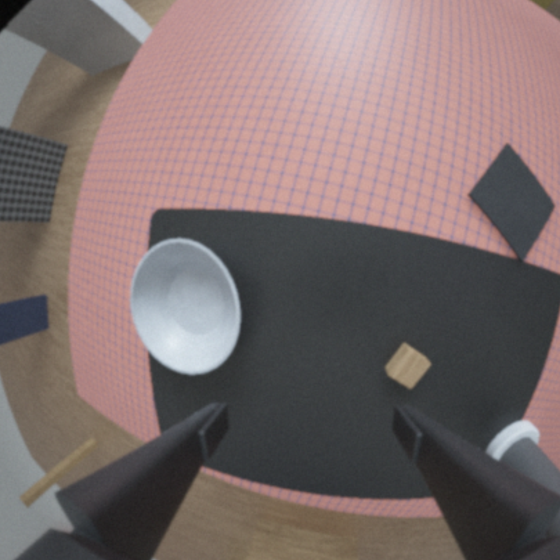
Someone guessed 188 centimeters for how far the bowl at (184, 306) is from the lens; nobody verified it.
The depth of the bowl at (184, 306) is 26 centimeters.
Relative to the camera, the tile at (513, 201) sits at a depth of 17 centimeters.
